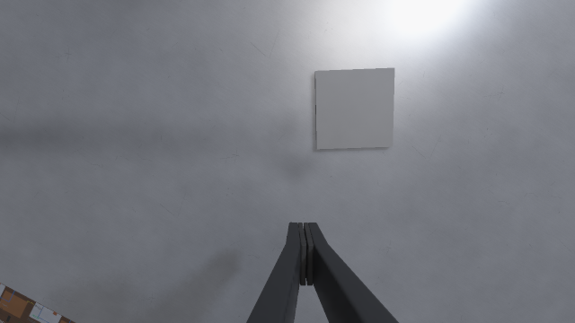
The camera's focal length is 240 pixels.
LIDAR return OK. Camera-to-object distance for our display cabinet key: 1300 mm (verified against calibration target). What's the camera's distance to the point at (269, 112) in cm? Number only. 21.5
